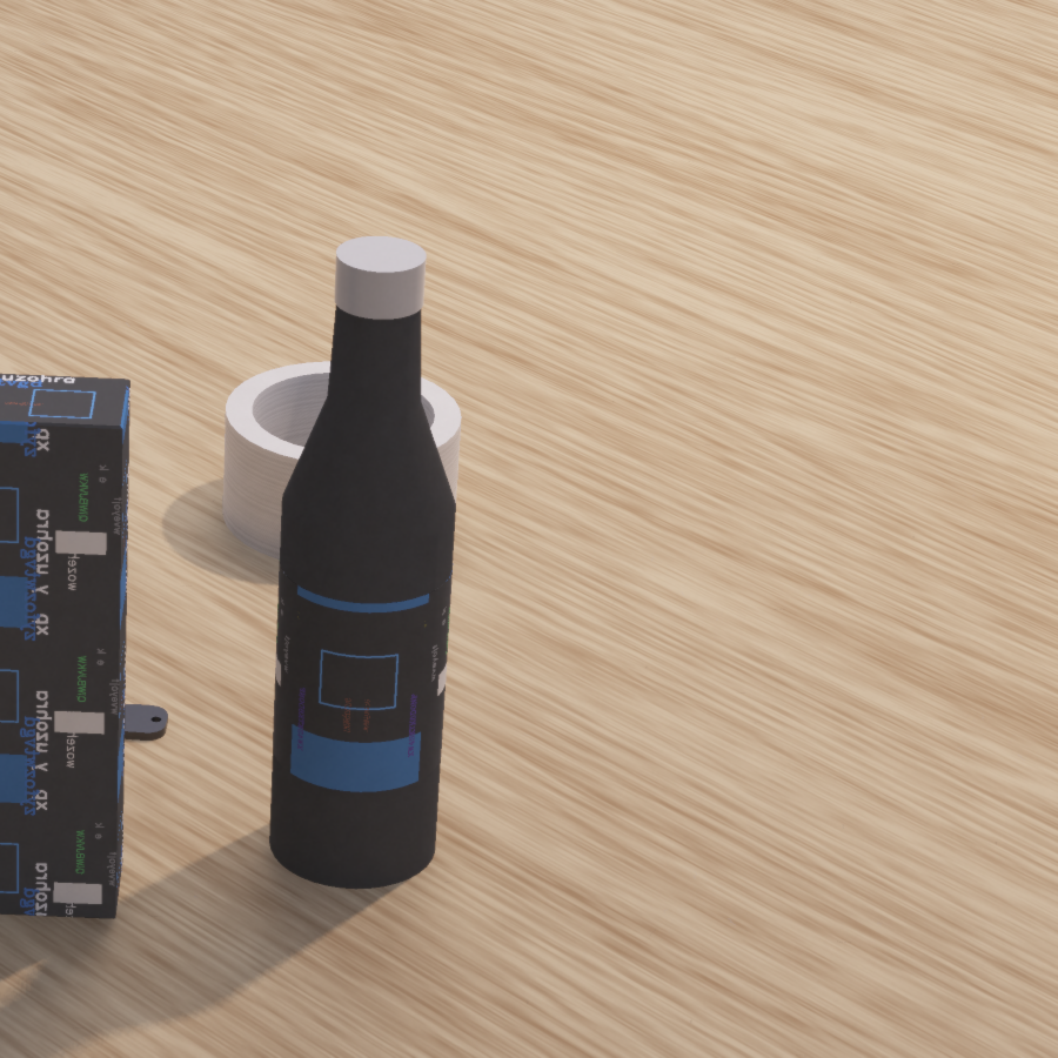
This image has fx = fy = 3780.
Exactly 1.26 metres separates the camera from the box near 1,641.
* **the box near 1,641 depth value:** 1.26 metres
